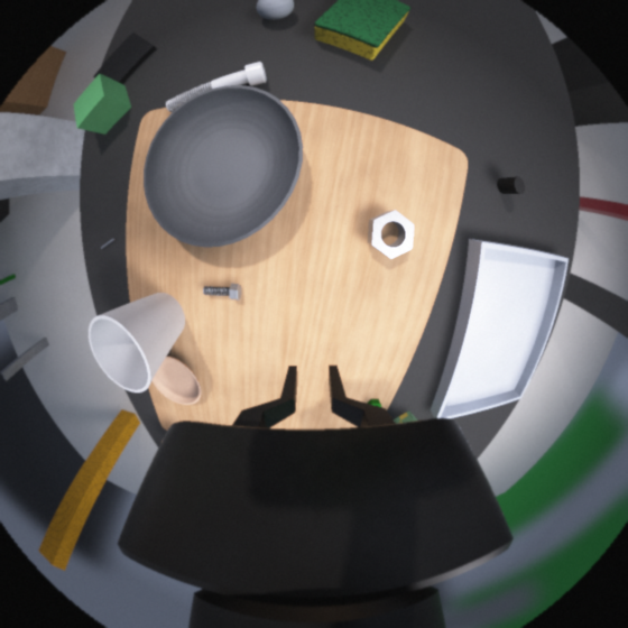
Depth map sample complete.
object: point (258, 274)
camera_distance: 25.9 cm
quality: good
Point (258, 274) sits 25.9 cm from the camera.
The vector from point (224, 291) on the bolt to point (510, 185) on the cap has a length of 37.1 cm.
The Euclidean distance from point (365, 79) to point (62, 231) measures 221.6 cm.
